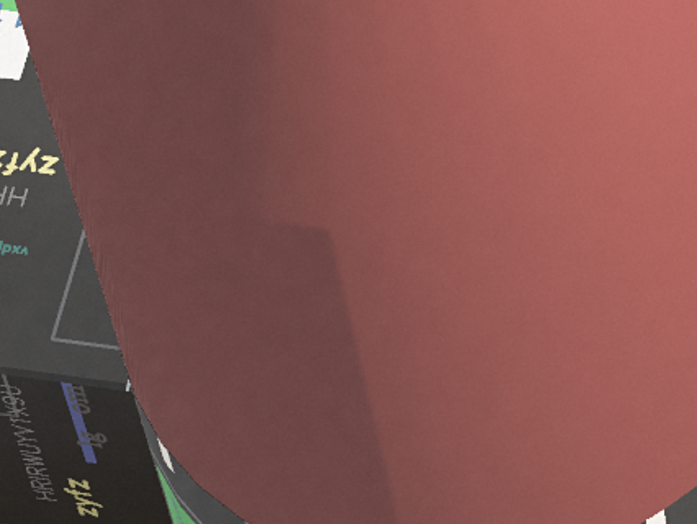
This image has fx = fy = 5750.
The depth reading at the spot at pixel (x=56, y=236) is 0.84m.
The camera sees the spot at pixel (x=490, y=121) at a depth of 0.62m.
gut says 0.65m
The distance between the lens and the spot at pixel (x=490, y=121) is 0.62m.
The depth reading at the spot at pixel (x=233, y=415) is 0.68m.
